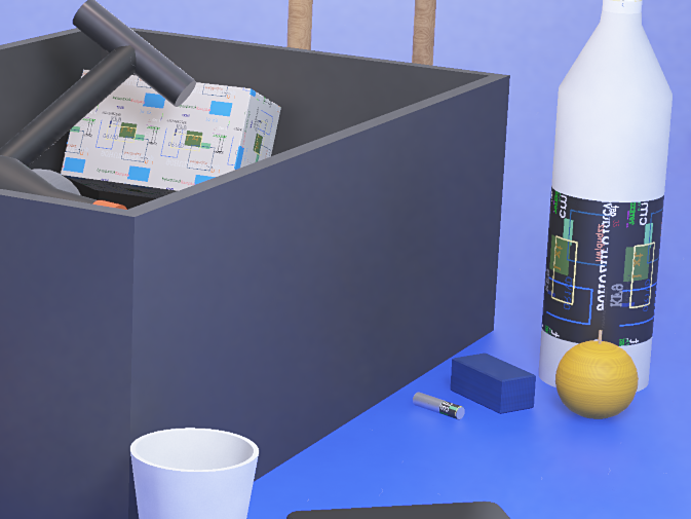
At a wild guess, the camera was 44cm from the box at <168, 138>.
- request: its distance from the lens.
Seen from the camera, the box at <168, 138> lies at a depth of 190cm.
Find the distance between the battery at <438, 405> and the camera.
The depth at the battery at <438, 405> is 170cm.
